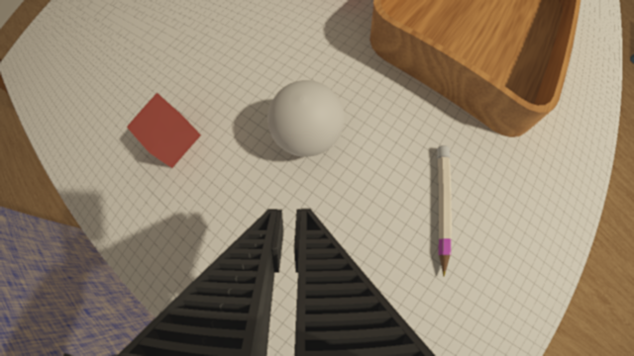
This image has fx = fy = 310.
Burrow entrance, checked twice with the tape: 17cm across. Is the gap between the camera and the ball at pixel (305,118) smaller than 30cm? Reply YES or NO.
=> YES.
